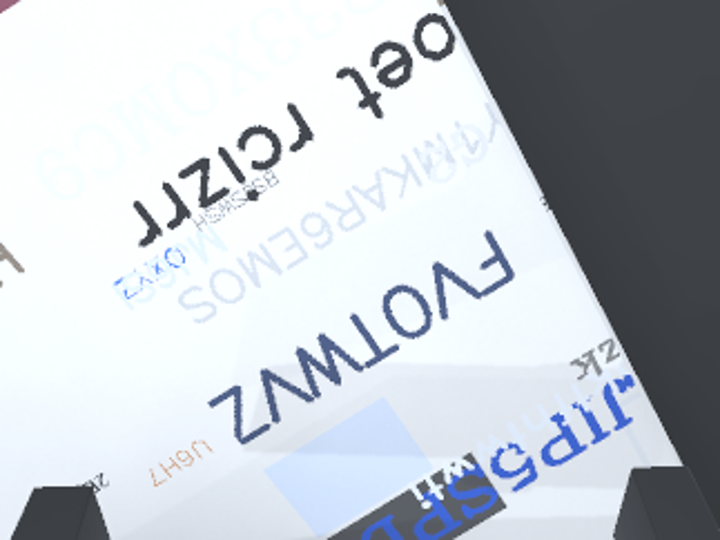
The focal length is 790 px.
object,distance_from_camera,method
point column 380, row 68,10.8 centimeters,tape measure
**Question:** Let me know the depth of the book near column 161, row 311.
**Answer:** In camera coordinates, the book near column 161, row 311 has a depth of 11.6 centimeters.

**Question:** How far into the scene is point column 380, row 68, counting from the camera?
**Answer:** Point column 380, row 68 sits 10.8 centimeters from the camera.

